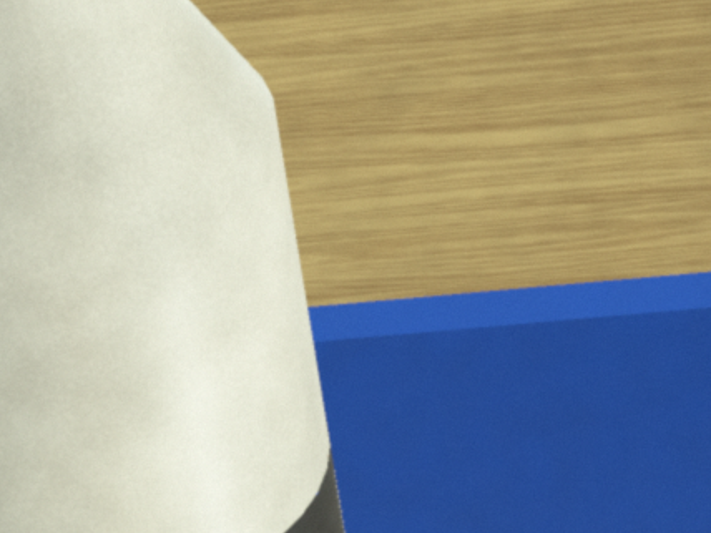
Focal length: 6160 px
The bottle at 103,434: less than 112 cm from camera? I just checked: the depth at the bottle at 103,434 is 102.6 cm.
yes

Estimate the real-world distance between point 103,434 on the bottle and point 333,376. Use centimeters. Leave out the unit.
77.4

